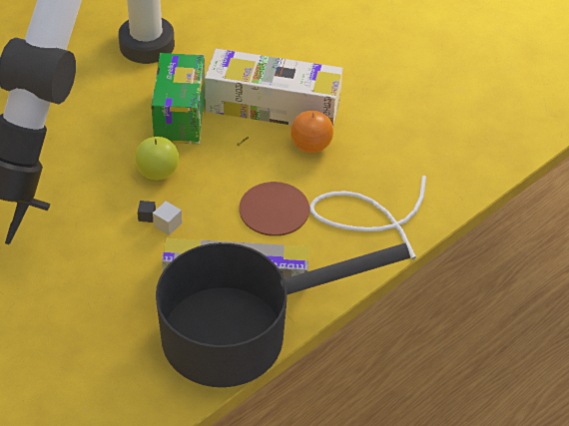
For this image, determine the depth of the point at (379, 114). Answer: 1.91 metres
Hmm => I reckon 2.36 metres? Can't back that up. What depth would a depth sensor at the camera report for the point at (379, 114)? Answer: 1.91 metres
